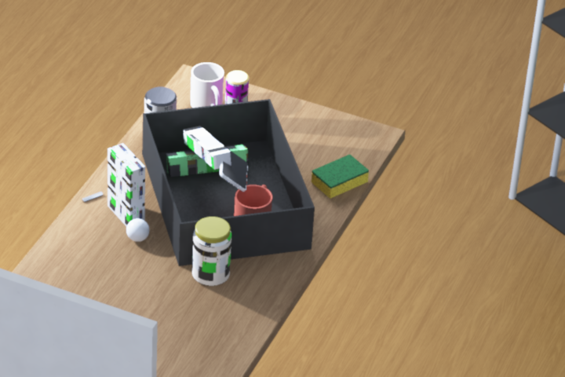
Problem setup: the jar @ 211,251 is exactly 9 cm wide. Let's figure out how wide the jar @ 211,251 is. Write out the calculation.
True span ≈ 9.0 cm (your figure)
Answer: 9.0 cm
